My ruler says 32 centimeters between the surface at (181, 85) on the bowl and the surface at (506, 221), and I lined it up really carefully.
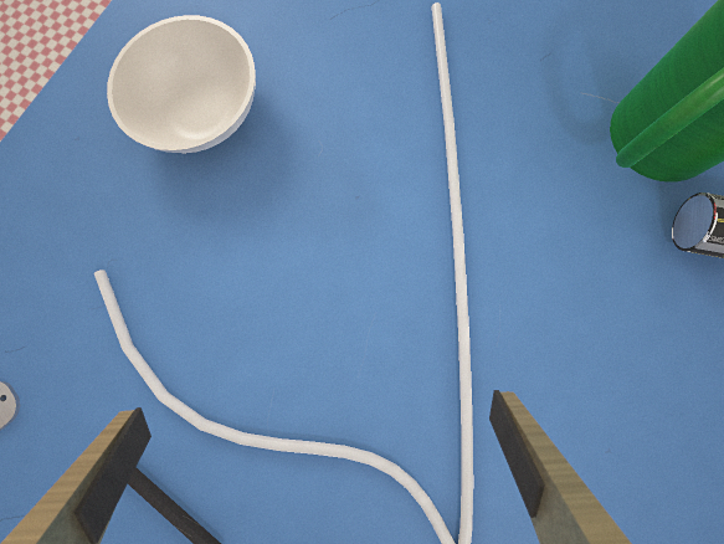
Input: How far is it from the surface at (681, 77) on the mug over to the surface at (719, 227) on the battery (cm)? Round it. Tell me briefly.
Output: 11 centimeters
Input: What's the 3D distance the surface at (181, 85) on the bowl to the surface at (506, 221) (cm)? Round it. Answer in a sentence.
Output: The stated value is 32 centimeters.
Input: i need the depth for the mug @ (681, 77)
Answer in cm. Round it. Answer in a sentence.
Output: It's 27 centimeters away.
